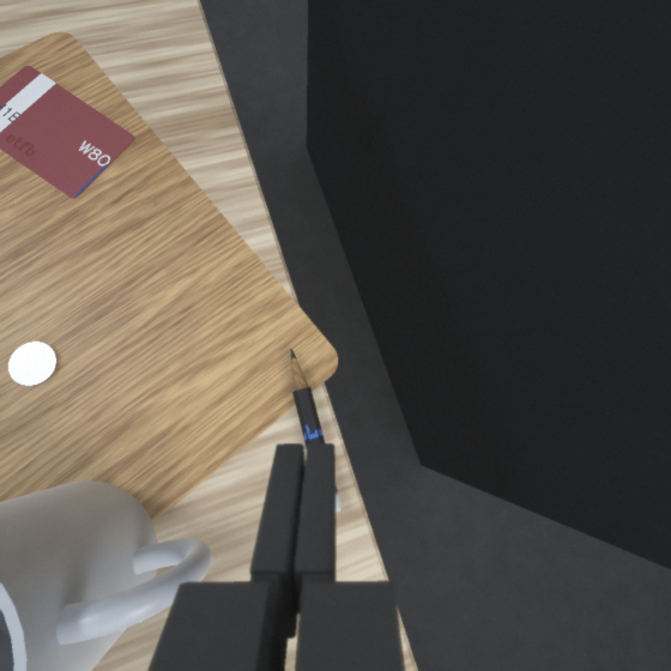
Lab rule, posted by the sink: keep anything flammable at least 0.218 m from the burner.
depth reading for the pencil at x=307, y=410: 0.191 m
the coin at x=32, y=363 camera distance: 0.192 m
